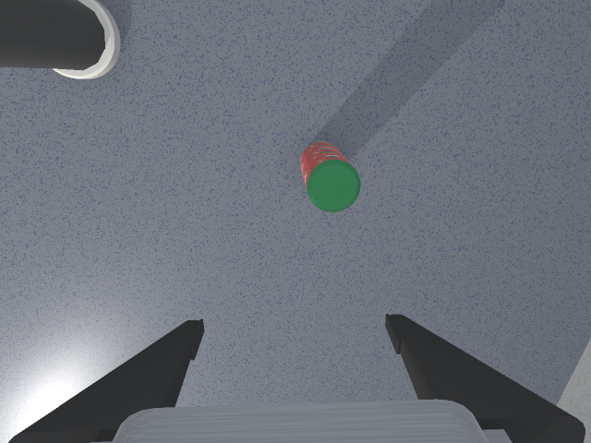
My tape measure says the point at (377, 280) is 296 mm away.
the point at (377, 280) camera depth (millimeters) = 296
